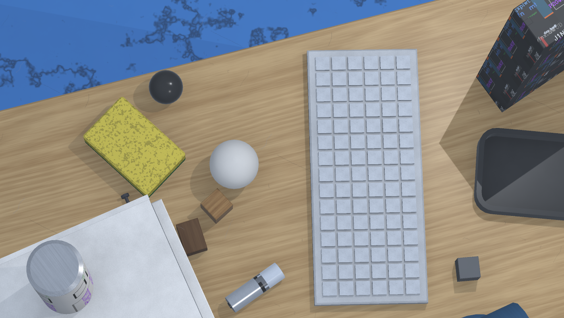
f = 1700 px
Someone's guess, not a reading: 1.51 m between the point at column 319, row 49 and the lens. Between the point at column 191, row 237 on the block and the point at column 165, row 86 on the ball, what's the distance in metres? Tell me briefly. ~0.18 m
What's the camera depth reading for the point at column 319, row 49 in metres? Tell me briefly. Estimated at 2.02 m.
